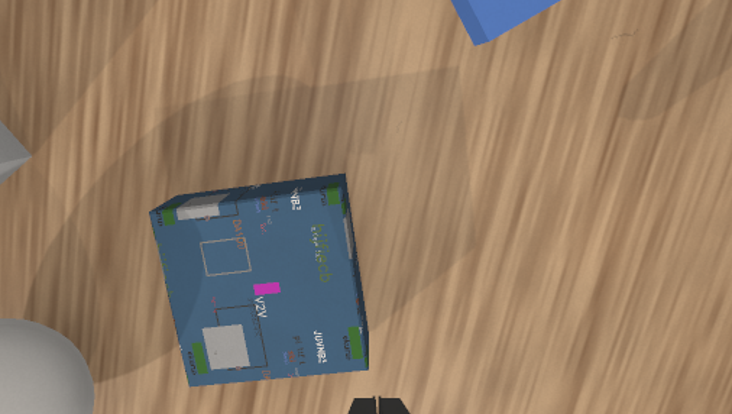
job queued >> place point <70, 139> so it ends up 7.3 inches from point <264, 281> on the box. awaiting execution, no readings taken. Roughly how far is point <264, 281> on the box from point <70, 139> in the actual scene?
Just about 3.6 inches.
